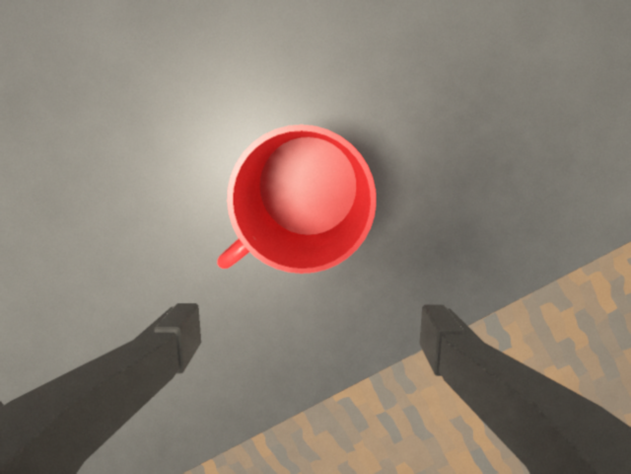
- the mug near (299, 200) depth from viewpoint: 32.3 centimetres
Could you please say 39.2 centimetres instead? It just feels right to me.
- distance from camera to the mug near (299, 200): 32.3 centimetres
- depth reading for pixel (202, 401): 37.3 centimetres
